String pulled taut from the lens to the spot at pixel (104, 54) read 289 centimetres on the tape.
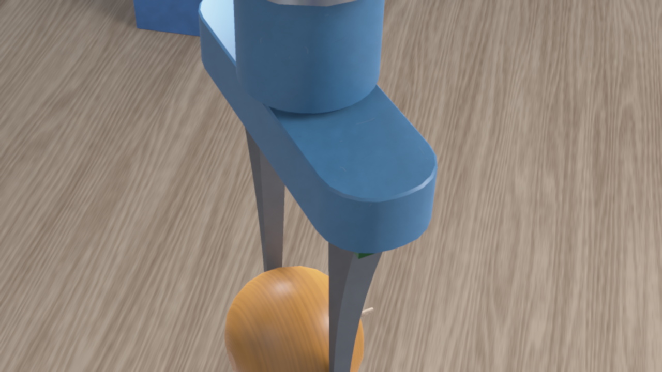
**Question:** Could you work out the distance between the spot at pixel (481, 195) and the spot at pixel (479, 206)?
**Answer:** About 4 centimetres.

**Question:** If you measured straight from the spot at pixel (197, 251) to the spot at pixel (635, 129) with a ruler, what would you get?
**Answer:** About 113.8 centimetres.

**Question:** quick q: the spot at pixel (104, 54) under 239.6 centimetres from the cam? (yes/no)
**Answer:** No.

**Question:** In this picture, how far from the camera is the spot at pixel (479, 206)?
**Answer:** About 244.5 centimetres.

